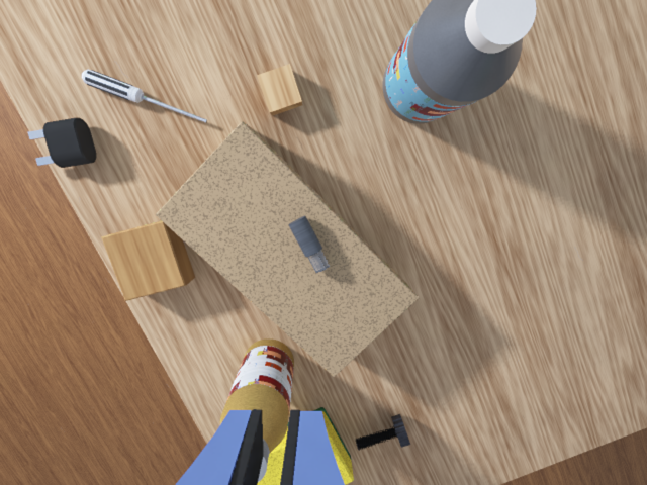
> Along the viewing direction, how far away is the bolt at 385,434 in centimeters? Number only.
37.3
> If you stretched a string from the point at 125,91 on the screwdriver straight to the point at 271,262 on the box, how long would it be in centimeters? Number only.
19.1
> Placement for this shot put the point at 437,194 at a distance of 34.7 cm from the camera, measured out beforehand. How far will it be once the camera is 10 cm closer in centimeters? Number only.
24.7
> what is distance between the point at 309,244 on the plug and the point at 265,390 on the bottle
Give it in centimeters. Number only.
11.8
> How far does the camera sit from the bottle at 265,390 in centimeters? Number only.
28.3
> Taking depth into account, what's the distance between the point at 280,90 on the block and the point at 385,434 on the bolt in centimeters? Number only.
34.2
